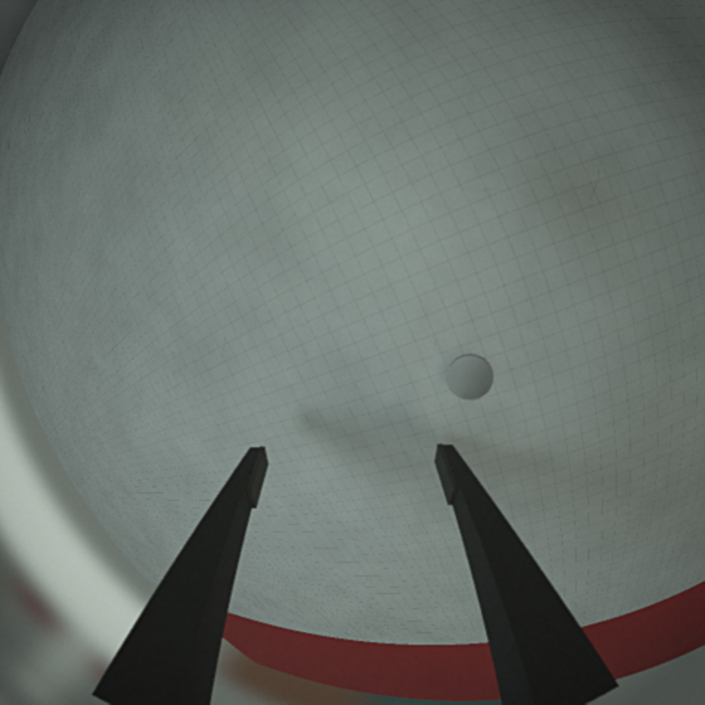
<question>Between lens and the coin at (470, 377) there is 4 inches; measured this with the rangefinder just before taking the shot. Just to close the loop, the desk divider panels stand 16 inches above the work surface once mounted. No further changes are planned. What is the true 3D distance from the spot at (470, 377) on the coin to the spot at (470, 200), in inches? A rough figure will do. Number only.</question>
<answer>2</answer>
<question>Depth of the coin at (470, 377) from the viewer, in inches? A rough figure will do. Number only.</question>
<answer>4</answer>
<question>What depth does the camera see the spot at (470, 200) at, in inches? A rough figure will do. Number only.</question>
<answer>3</answer>
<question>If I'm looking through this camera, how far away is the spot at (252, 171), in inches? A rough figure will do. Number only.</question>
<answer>4</answer>
